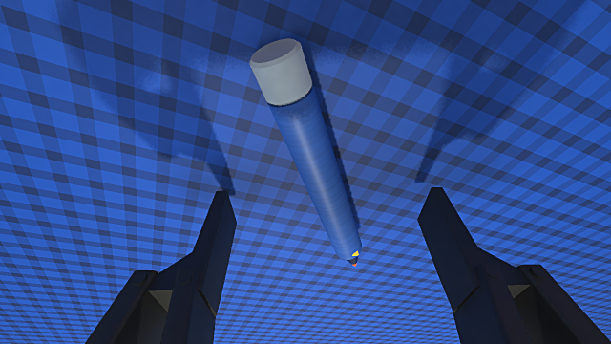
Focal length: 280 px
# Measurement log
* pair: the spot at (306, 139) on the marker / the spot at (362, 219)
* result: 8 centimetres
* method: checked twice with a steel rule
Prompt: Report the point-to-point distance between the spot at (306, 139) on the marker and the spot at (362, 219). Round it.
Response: 8 centimetres.

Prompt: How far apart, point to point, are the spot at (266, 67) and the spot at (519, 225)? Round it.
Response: 18 centimetres.

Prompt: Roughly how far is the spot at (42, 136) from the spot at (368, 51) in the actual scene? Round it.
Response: 13 centimetres.

